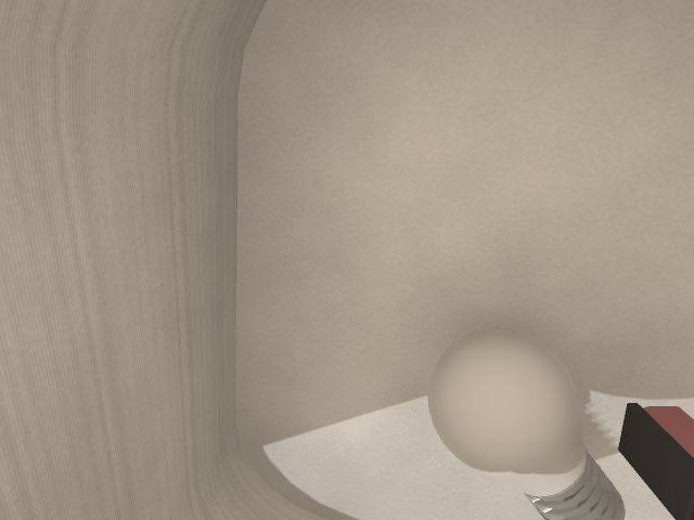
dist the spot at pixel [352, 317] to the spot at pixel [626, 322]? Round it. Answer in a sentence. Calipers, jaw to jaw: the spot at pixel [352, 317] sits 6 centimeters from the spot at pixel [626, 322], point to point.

The segment joining the spot at pixel [352, 317] and the spot at pixel [626, 322] has a length of 6 centimeters.

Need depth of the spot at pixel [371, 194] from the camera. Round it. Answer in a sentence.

Seen from the camera, the spot at pixel [371, 194] lies at a depth of 10 centimeters.

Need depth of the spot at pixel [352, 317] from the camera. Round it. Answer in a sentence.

The depth at the spot at pixel [352, 317] is 12 centimeters.

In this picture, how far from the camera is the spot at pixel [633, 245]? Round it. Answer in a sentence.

The camera is separated from the spot at pixel [633, 245] by 9 centimeters.

